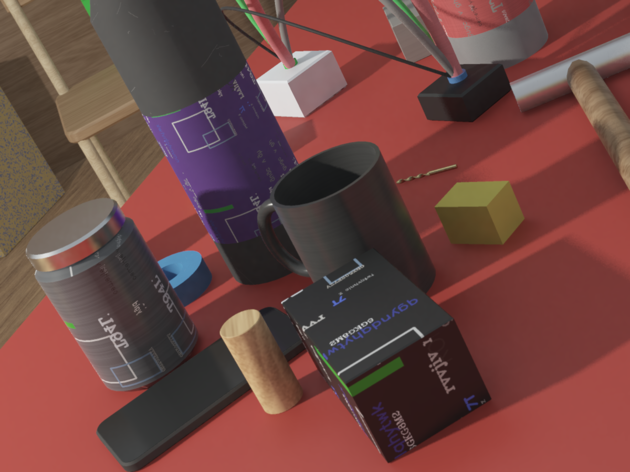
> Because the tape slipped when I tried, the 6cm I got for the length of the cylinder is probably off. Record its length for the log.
7cm
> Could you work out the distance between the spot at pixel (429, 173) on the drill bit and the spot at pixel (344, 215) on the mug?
21cm
